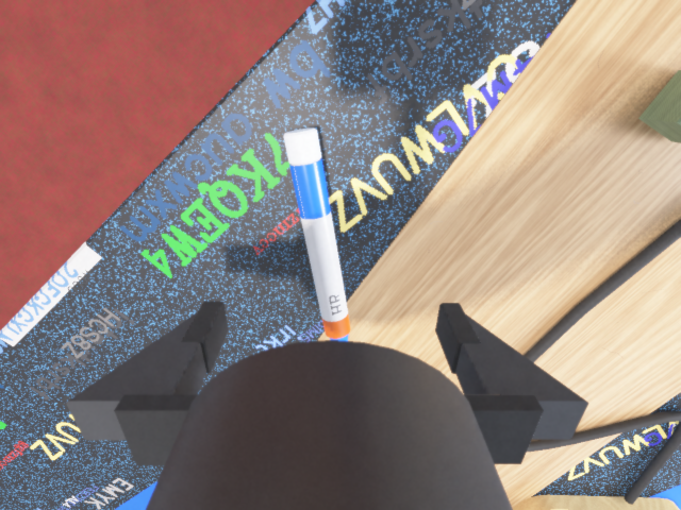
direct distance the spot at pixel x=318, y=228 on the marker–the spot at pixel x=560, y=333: 0.16 metres
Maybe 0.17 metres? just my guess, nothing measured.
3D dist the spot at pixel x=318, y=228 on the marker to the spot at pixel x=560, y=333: 0.16 metres
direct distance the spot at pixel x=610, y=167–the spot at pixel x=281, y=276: 0.18 metres
